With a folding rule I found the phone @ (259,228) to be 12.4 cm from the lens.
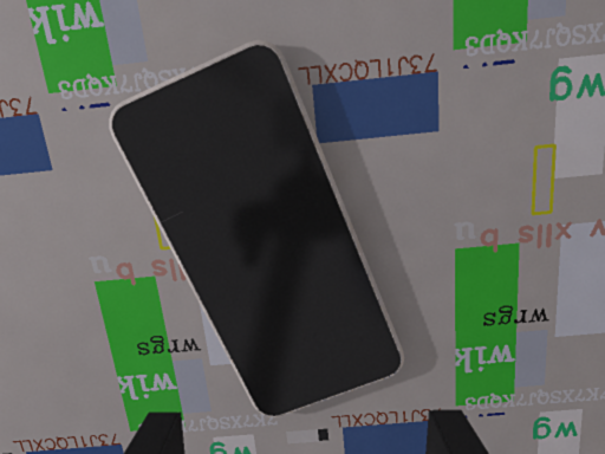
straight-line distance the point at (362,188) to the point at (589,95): 7.2 cm
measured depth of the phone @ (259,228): 12.4 cm
